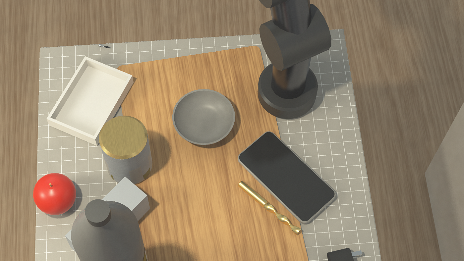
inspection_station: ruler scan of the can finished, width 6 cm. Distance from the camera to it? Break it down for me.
True size = 6.0 cm (as stated)
Endpoints: (103, 154), (149, 145)
Size in pixels = √((149 − 103)² + (154 − 145)²) = 47 px
Focal length ≈ 850 px
Depth = focal length × true size ÷ size in pixels = 850 × 6.0 ÷ 47 = 108.5 cm
